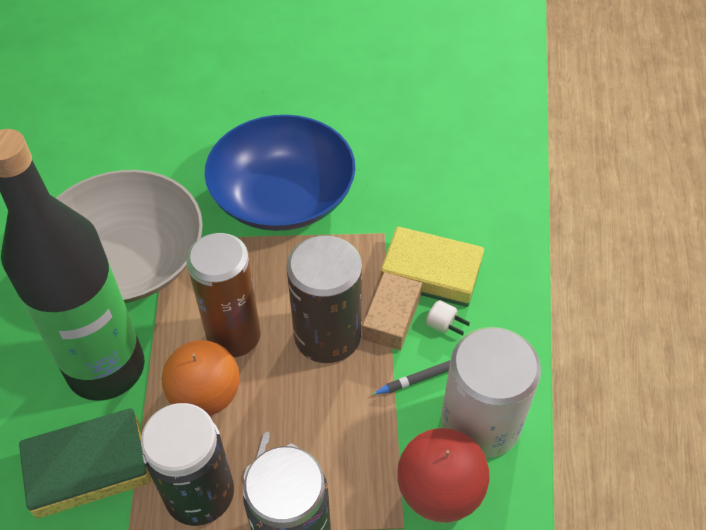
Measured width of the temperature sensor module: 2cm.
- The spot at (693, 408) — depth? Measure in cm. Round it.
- 173cm
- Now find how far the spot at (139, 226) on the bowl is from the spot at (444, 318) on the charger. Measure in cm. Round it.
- 34cm
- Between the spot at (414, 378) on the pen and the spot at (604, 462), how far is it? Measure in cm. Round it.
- 100cm
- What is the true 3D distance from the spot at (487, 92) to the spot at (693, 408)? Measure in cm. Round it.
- 99cm
